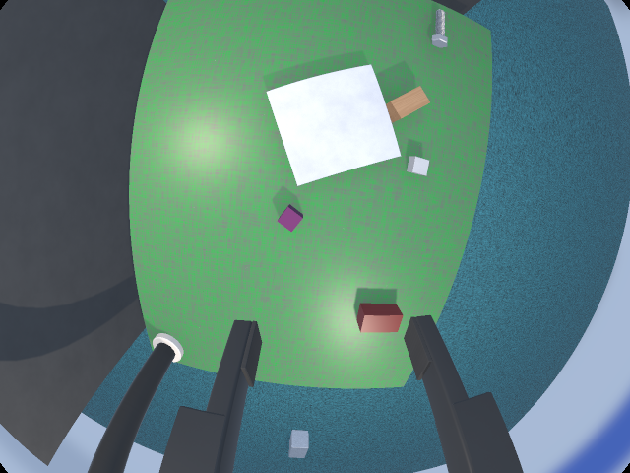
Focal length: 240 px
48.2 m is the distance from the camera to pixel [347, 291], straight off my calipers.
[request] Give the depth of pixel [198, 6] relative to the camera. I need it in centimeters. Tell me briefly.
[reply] That's 29.4 centimetres.
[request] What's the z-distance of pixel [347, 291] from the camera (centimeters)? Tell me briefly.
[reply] It looks closer to 48.2 centimetres, so I'd double-check that 48.2 m.
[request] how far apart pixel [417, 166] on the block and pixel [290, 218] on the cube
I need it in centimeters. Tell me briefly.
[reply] Roughly 24 centimetres.
